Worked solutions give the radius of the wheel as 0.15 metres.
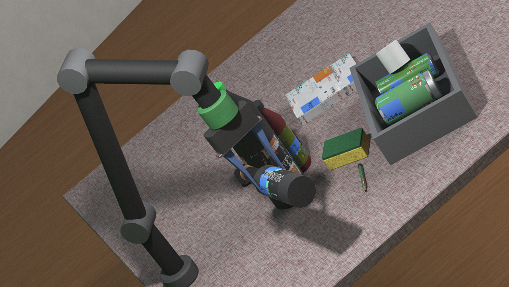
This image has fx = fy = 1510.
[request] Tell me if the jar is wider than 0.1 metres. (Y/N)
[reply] N
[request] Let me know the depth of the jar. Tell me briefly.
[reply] The jar sits 3.11 metres from the camera.
